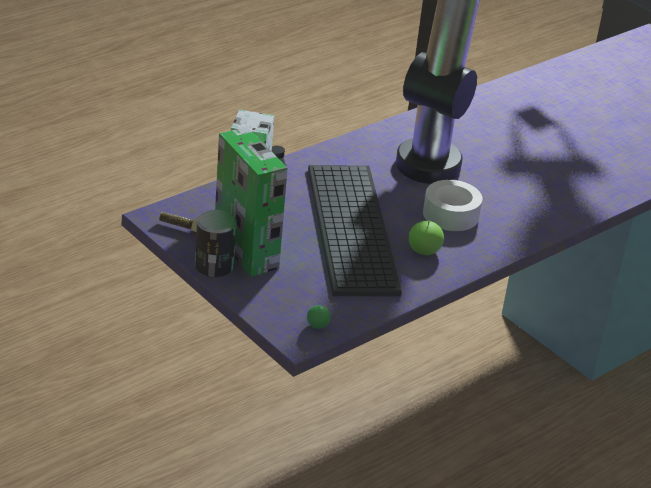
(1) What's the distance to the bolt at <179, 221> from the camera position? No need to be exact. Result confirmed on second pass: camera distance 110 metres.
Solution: Roughly 2.8 metres. The 110 metres figure must have the wrong number or unit.
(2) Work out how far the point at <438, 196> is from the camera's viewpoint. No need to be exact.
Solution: 3 metres
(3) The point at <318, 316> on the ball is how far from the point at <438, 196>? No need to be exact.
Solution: 0.5 metres
